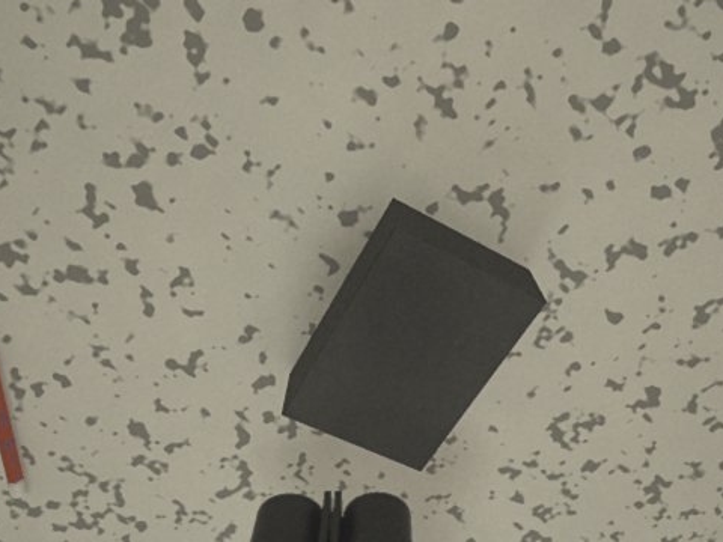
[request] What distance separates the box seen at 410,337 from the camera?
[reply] 24.2 centimetres
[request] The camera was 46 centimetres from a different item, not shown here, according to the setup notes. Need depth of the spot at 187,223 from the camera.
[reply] 25.6 centimetres
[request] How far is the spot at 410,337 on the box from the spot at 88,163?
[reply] 14.1 centimetres
